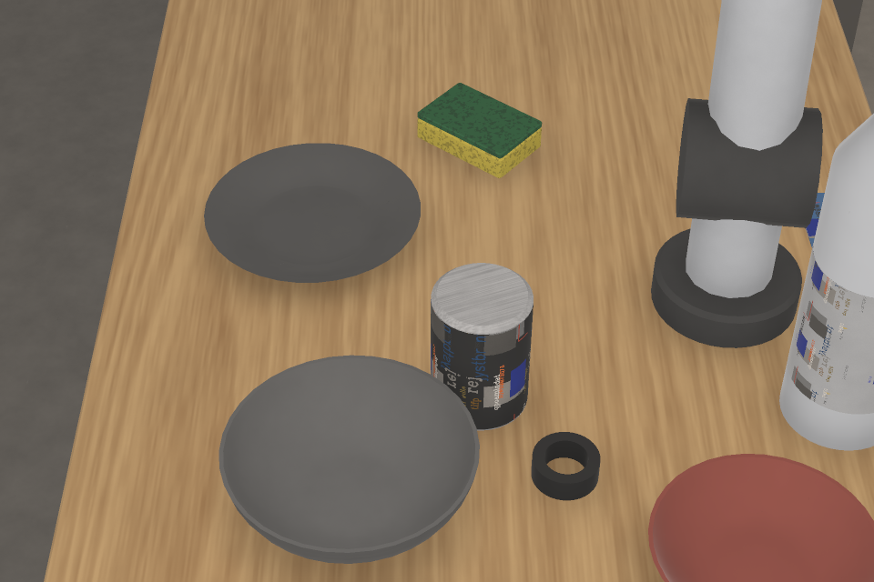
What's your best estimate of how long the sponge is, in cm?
10.3 cm
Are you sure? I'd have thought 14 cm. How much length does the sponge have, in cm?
10.3 cm
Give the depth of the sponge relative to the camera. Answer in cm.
141 cm
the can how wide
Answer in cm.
7.2 cm
